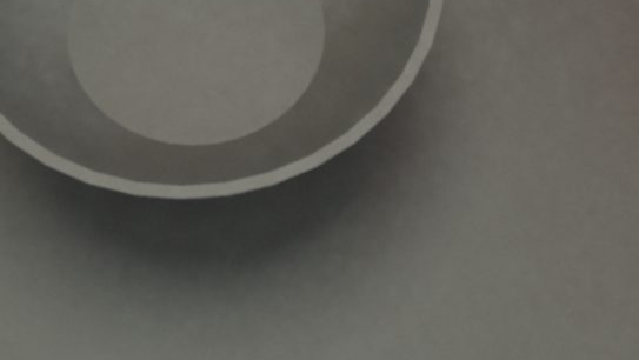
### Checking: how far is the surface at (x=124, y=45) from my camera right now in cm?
51.3cm.

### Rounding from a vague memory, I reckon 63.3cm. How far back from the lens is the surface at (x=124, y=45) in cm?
51.3cm.

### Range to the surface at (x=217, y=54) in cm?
51.2cm.

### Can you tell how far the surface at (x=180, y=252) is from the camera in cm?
49.4cm.

